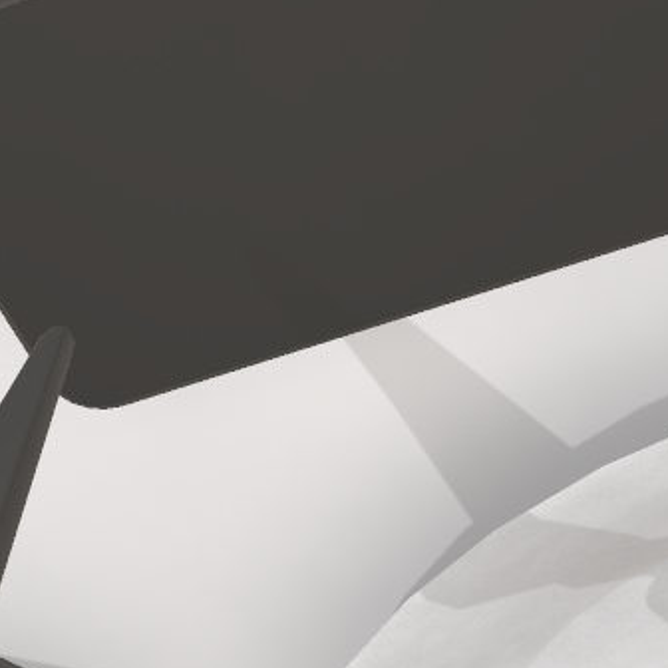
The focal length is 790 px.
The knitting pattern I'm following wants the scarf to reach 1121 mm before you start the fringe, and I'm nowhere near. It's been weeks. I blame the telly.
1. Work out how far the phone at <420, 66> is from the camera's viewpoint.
116 mm
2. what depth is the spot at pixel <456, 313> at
150 mm
